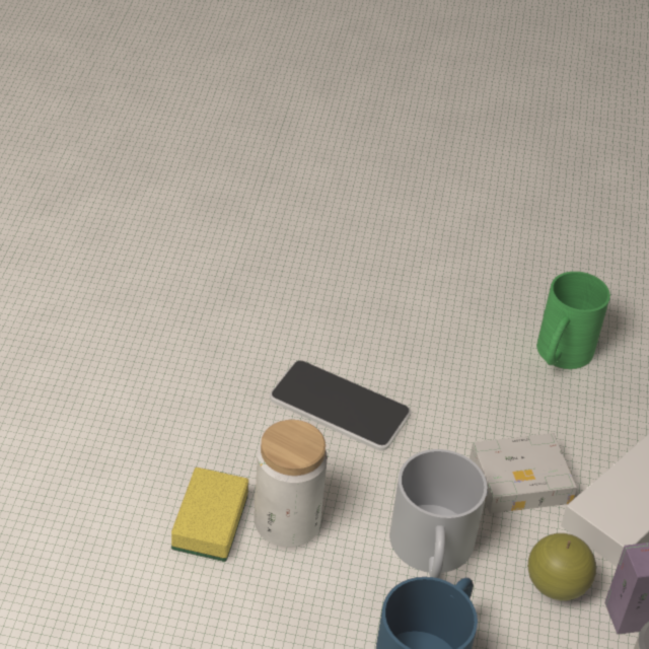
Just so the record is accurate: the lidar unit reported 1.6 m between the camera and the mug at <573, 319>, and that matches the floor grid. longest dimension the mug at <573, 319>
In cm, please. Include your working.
Distance from the camera ~ 160.0 cm (your figure)
Opposite edges: (561, 367), (584, 272)
Apparent size = sqrt((584 - 561)**2 + (367 - 272)**2) = 98 px
Focal length ~ 1490 px
True size = distance from the camera * apparent size / focal length = 160.0 * 98 / 1490 = 10.5 cm
